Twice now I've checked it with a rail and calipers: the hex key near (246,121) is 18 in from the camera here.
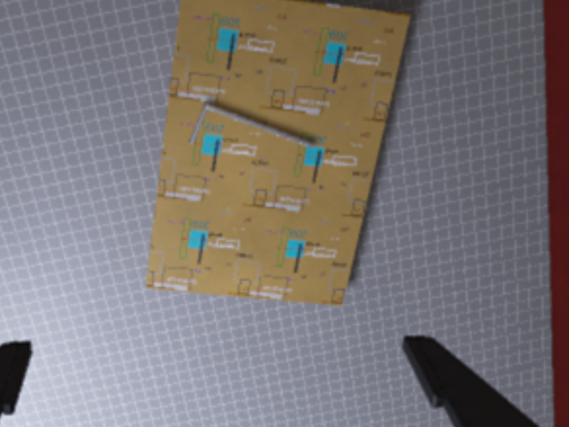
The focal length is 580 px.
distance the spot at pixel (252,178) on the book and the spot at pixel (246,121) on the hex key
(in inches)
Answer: around 2 in
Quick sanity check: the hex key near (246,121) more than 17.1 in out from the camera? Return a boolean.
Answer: true
